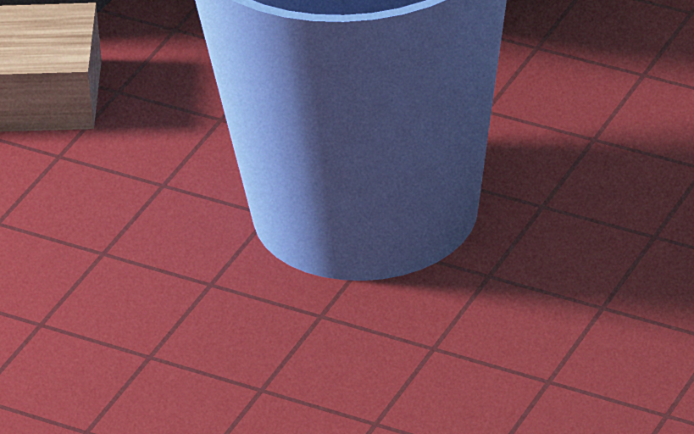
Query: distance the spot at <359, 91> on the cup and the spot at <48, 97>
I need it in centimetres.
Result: As the crow flies, the spot at <359, 91> on the cup to the spot at <48, 97> is 13.7 centimetres.
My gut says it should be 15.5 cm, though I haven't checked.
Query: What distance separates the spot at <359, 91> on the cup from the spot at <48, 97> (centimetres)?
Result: Going straight from the spot at <359, 91> on the cup to the spot at <48, 97> covers 13.7 centimetres.
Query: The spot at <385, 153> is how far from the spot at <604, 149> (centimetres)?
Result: The distance from the spot at <604, 149> to the spot at <385, 153> is 9.7 centimetres.
